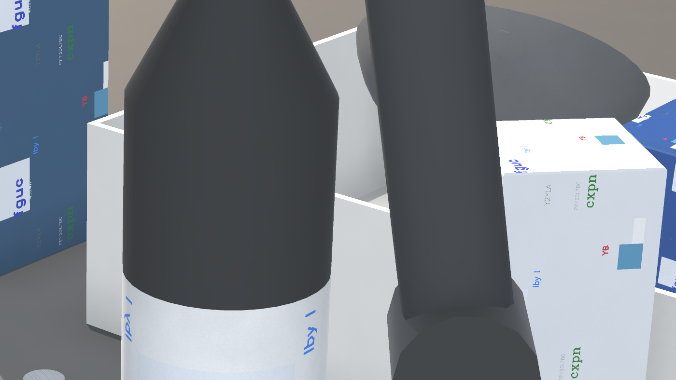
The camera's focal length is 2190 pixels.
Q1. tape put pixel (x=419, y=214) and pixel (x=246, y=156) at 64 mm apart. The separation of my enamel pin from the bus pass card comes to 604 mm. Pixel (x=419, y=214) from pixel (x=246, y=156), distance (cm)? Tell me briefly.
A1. Straight line: 6.4 centimeters.

